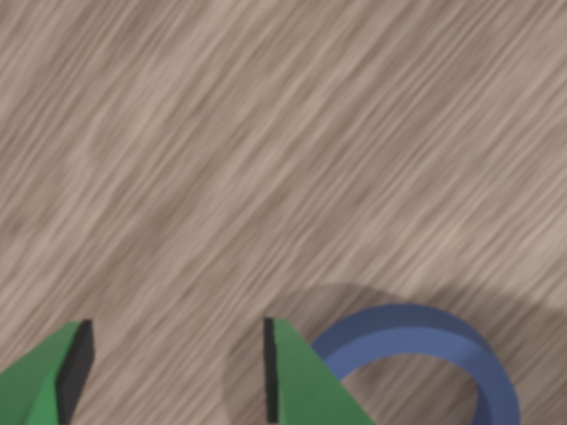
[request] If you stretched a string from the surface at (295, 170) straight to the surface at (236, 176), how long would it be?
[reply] Looks like 2.5 centimeters.
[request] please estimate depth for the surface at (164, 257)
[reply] Approximately 35.9 centimeters.
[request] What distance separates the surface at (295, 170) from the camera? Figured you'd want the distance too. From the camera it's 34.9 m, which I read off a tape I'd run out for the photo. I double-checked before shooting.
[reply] Roughly 34.9 centimeters. The 34.9 m figure must have the wrong number or unit.
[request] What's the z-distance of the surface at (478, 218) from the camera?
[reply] 36 centimeters.
